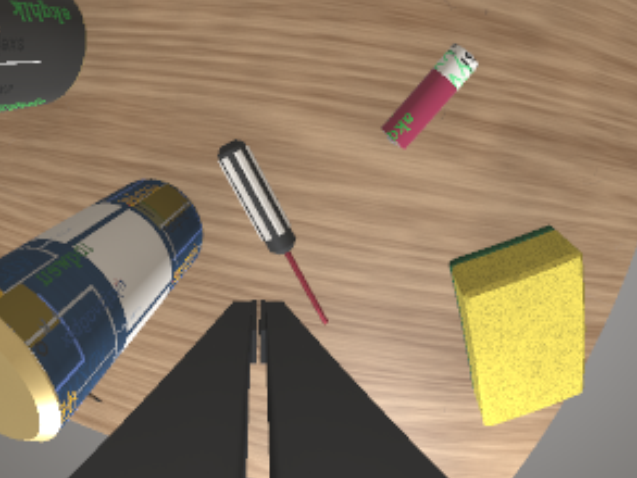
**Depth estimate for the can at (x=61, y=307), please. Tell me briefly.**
Its depth is about 104 mm.

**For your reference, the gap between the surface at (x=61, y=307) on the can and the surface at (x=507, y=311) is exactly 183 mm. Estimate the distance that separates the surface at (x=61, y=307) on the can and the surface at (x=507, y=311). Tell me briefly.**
According to the information above, 183 mm.

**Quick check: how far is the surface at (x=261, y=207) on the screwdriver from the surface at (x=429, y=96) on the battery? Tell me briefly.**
It comes to 93 mm.

